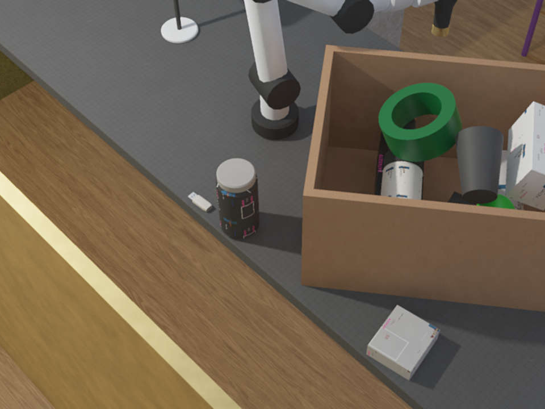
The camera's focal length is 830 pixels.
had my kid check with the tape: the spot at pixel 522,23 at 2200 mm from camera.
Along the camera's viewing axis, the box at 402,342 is 889 mm out.
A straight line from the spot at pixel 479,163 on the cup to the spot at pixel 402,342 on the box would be 209 mm long.
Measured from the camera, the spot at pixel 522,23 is 2200 mm away.
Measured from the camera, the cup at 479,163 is 867 mm away.
